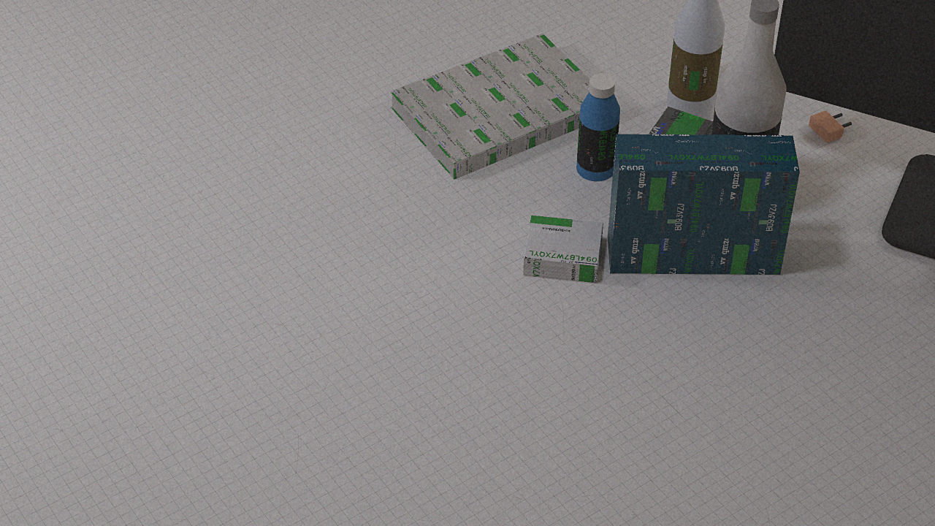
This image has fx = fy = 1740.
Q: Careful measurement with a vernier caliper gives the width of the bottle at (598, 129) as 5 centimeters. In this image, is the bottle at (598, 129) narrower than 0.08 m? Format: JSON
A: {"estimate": true}
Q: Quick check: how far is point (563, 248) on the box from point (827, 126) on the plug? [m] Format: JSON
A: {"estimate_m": 0.45}
